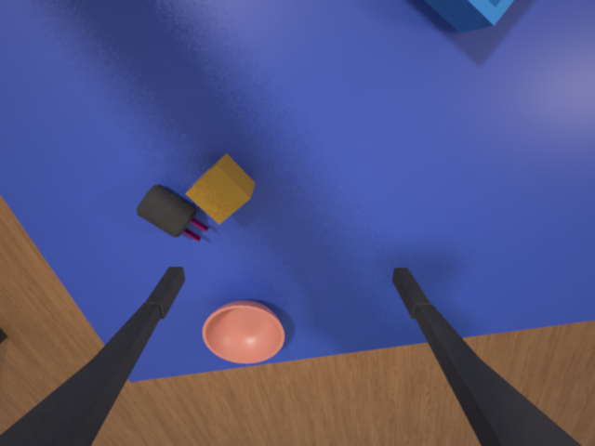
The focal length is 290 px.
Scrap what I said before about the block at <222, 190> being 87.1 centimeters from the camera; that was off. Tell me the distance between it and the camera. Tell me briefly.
Roughly 21 centimeters.
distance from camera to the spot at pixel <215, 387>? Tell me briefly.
About 165.6 centimeters.
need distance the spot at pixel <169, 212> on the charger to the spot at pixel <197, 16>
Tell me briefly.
13.6 centimeters or so.
